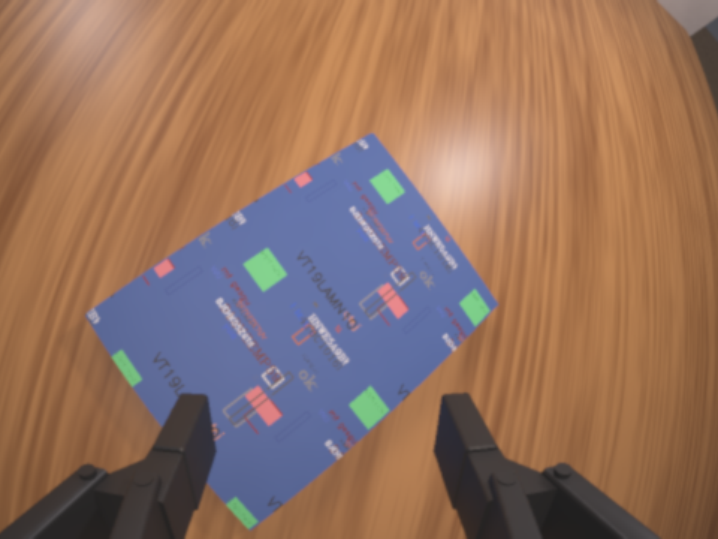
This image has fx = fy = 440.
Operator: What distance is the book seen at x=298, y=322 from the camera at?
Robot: 20 cm
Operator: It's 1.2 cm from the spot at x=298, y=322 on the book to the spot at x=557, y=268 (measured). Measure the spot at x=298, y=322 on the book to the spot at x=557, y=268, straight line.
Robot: About 19.1 cm, going by the photo. Is 1.2 cm a typo?
